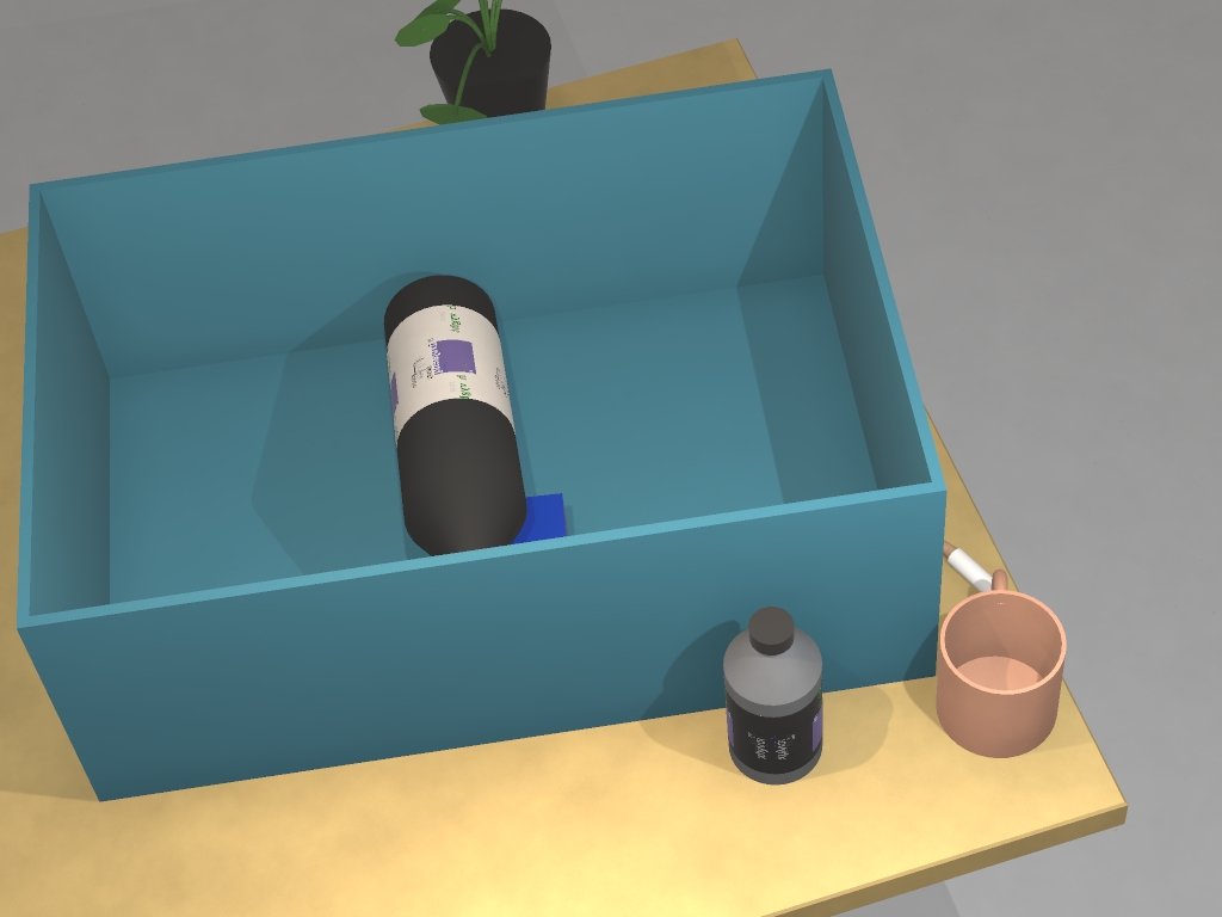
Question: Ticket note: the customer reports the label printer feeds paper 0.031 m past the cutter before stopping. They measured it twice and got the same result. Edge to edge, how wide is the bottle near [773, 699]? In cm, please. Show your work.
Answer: Depth ≈ 160.2 cm
Endpoints: (726, 696), (821, 696)
Size in pixels = 821 - 726 = 95 px
Focal length ≈ 2400 px
Real size = depth × size in pixels / focal length = 160.2 × 95 / 2400 = 6.3 cm
